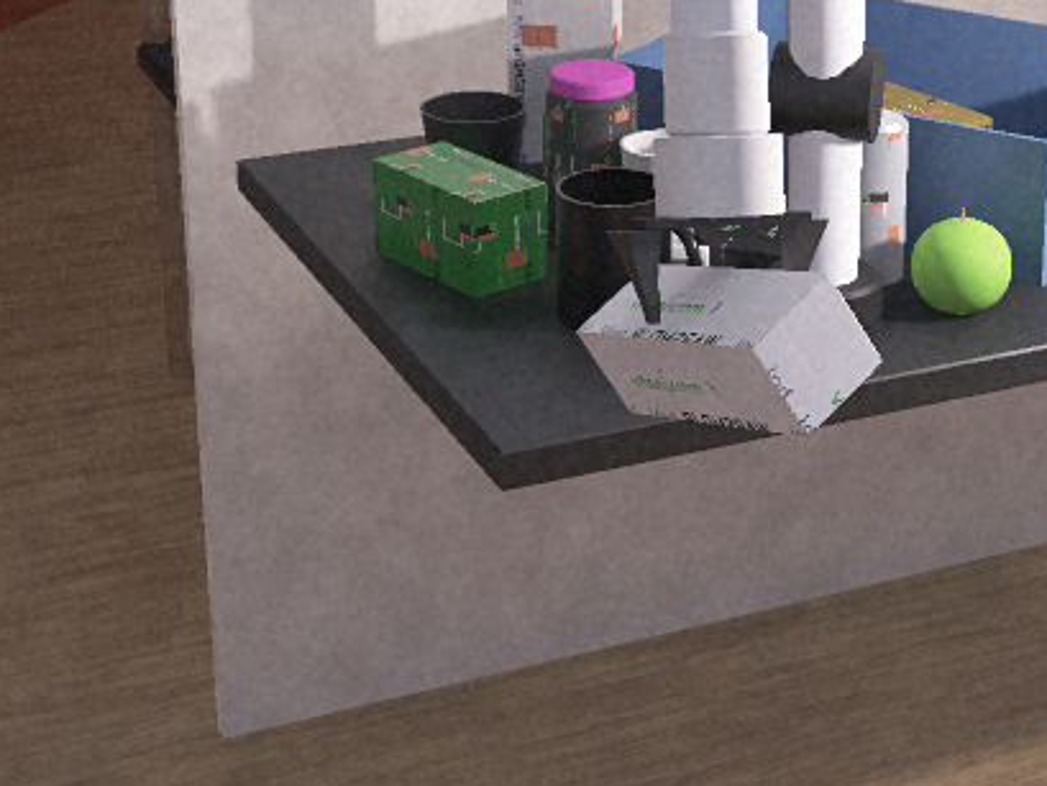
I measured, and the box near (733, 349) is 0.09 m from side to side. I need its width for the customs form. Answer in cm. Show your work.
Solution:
Actual span ≈ 9.0 cm, as given
Answer: 9.0 cm
